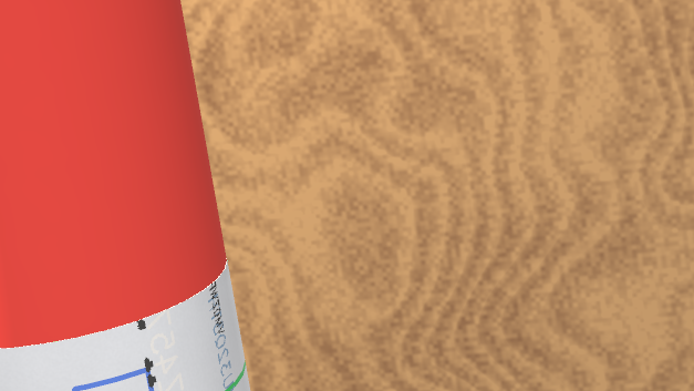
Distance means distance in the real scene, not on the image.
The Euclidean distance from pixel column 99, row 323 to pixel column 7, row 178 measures 4.2cm.
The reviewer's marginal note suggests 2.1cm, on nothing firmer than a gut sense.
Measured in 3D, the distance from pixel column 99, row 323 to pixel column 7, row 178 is 4.2cm.
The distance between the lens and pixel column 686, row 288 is 64.8cm.
